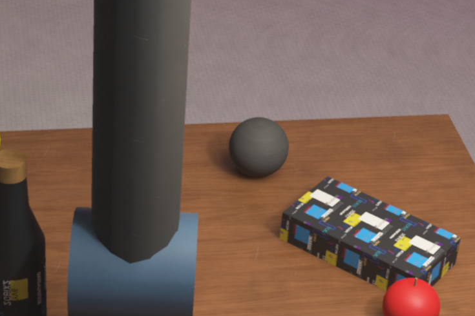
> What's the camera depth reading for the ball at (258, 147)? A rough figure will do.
Around 1.6 m
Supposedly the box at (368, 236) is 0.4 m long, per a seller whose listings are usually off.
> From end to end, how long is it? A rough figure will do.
Around 0.2 m
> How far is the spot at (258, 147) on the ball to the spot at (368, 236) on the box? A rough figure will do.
Around 0.2 m
